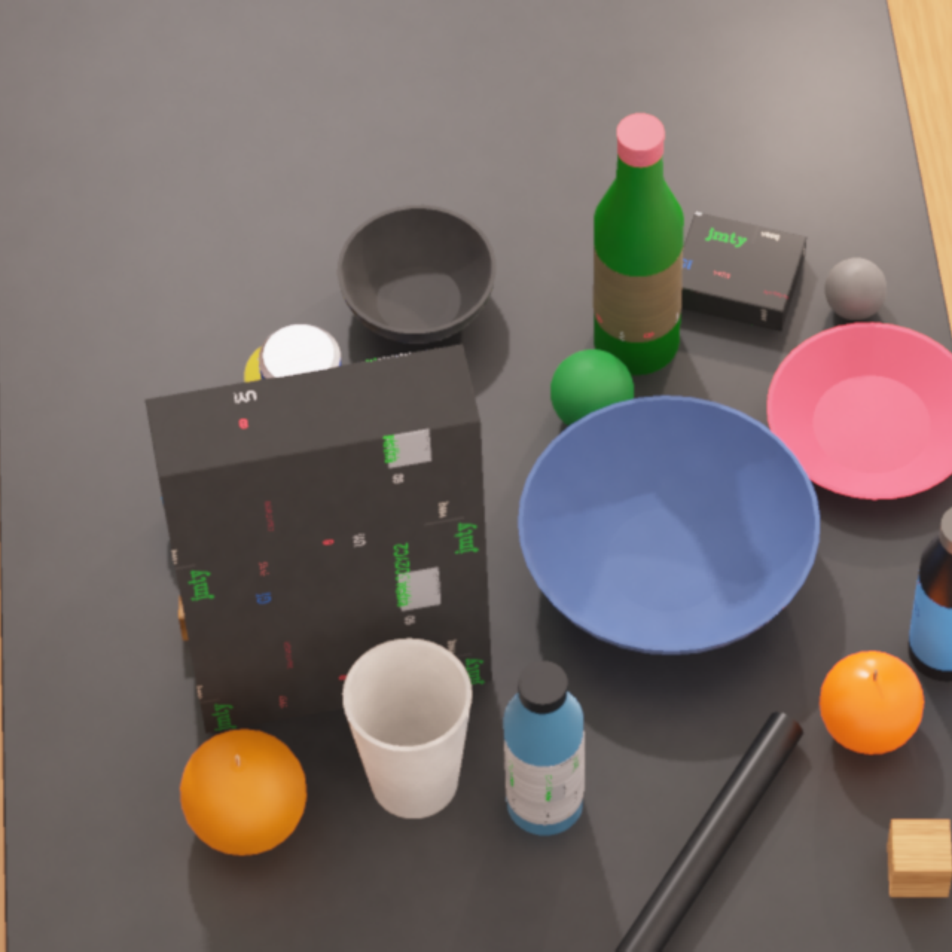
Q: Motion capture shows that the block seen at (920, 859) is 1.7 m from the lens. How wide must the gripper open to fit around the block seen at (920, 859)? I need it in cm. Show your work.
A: Distance = 170.0 cm (as stated)
Edge pixels: (888, 858), (951, 858)
Size in the image = 951 - 888 = 63 px
Focal length ~ 3580 px
Actual size = distance * size in the image / focal length = 170.0 * 63 / 3580 = 3.0 cm
